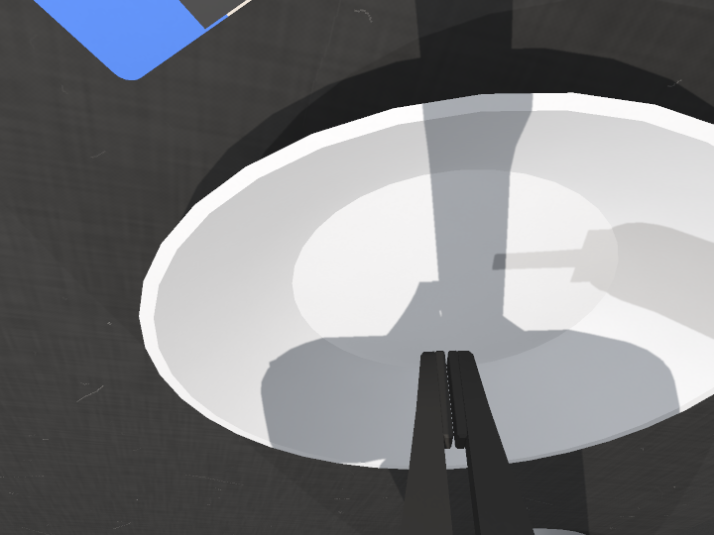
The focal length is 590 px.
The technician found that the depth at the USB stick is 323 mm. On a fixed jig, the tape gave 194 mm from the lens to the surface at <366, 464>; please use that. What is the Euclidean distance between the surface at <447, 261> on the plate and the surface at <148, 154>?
72 mm
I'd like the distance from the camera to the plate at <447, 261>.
145 mm
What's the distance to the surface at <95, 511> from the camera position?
305 mm
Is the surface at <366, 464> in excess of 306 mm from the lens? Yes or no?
no
